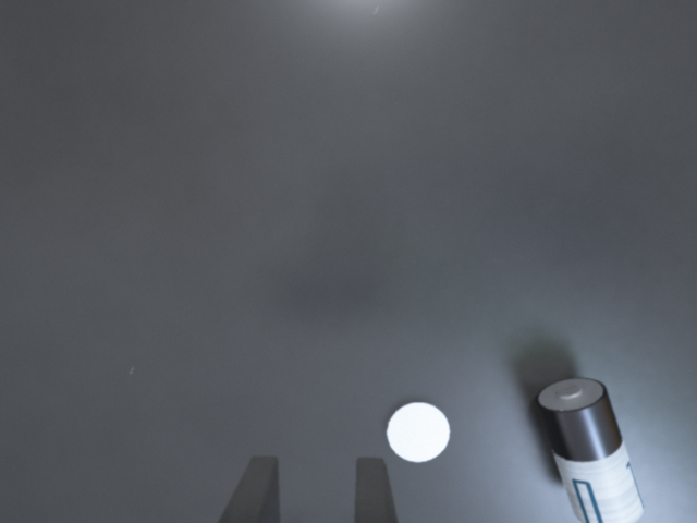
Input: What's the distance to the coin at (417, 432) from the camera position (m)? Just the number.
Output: 0.205
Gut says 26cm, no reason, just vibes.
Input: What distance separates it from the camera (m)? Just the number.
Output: 0.205
